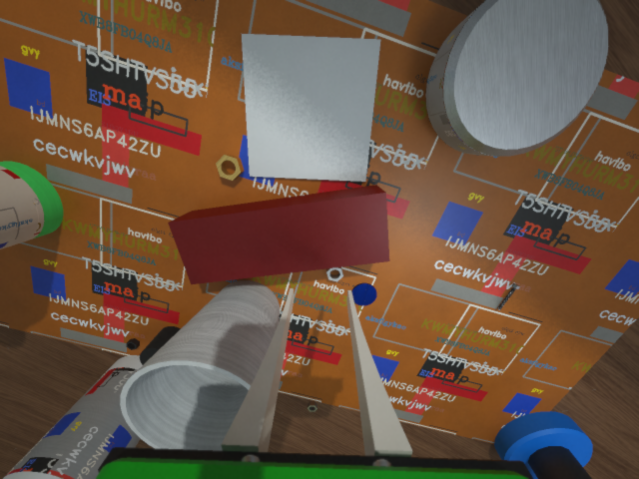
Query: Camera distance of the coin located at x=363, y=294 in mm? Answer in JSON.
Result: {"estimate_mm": 223}
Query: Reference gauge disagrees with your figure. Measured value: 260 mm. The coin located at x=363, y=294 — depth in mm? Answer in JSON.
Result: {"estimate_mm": 260}
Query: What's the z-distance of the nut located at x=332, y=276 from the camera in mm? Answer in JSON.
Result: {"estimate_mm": 251}
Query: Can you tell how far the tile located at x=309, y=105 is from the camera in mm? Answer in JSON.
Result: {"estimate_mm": 198}
